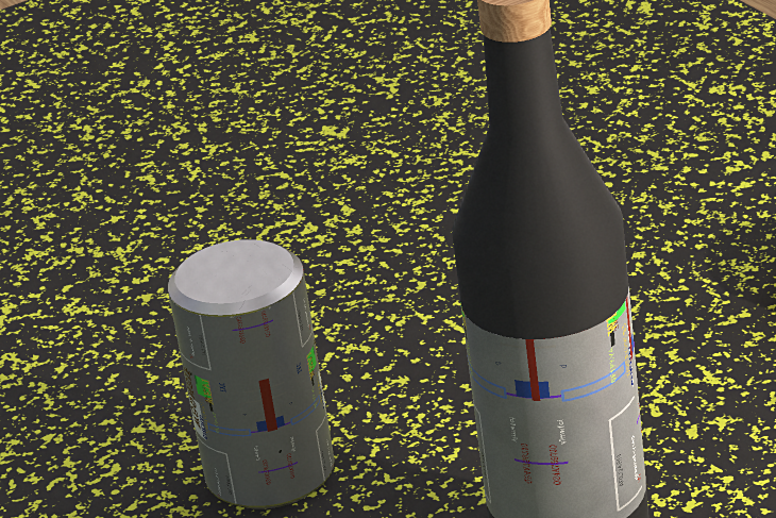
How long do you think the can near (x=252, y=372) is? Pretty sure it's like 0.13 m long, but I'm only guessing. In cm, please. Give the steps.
Depth ≈ 139.2 cm
Opposite edges: (229, 242), (273, 507)
Size in the image = √((273 - 229)² + (507 - 242)²) = 269 px
Focal length ≈ 2820 px
Real size = depth × size in the image / focal length = 139.2 × 269 / 2820 = 13.3 cm
